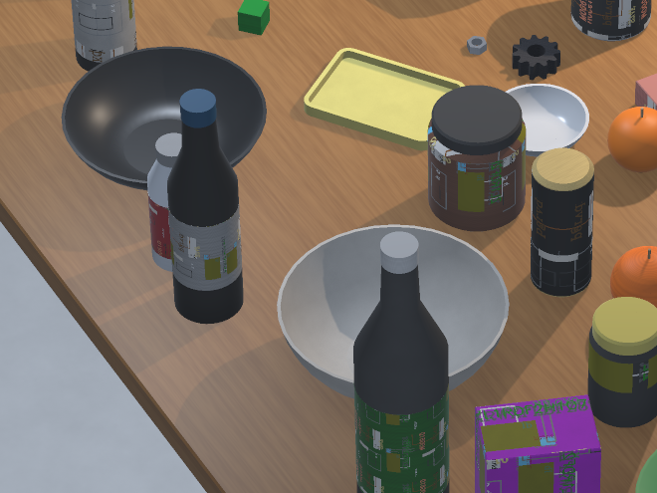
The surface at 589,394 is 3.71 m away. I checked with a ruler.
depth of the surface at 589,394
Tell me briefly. 3.71 m, as you mentioned.
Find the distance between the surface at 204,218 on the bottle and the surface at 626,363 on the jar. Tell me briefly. I get 0.38 m.
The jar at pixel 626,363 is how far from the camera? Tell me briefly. It's 3.65 m away.
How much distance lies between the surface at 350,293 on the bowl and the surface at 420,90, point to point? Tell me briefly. I get 0.29 m.
